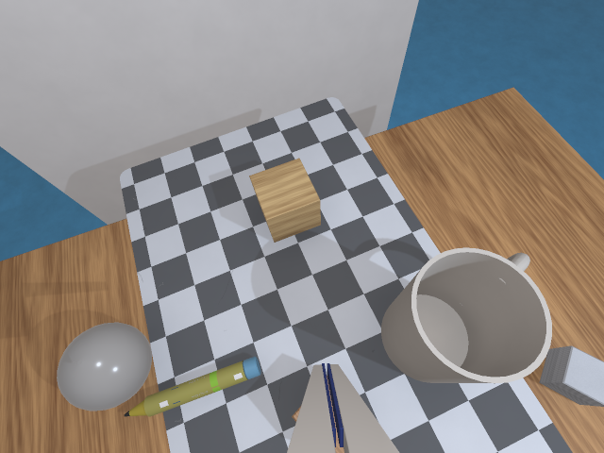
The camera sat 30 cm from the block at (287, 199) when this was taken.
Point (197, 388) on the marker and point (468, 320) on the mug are 23.9 cm apart.
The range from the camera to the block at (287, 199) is 30 cm.
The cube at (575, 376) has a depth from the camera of 24.3 cm.
